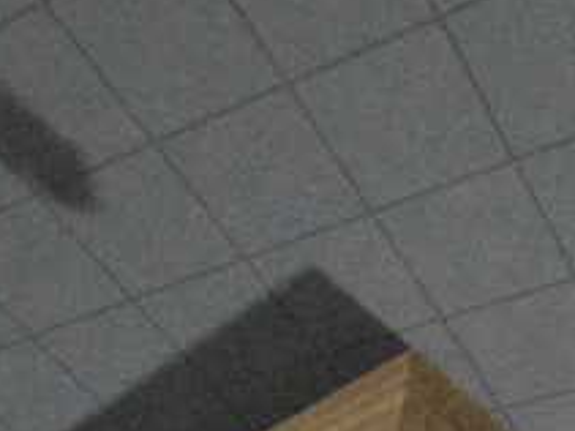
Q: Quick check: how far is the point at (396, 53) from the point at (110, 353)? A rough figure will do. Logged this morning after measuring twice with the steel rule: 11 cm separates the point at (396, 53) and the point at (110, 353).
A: Straight line: 11 cm.
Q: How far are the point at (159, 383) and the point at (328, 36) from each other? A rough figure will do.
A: 11 cm
